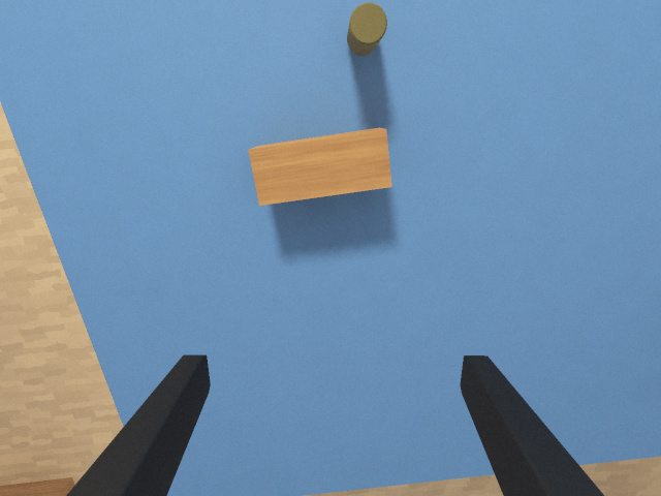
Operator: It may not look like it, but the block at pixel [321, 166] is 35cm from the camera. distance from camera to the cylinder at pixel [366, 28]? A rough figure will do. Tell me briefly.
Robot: 31cm.
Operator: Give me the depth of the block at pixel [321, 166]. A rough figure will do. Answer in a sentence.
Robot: The depth is 35cm.
